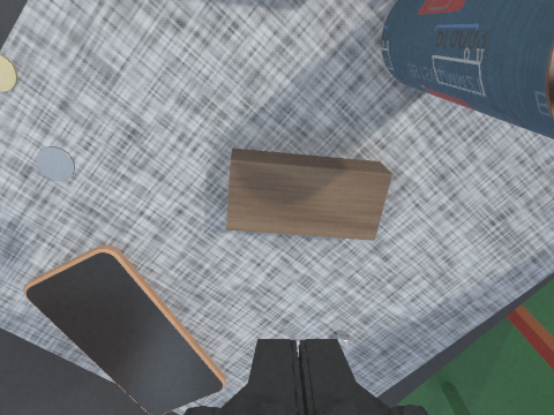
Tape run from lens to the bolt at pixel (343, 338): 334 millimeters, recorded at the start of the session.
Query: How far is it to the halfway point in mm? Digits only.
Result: 167
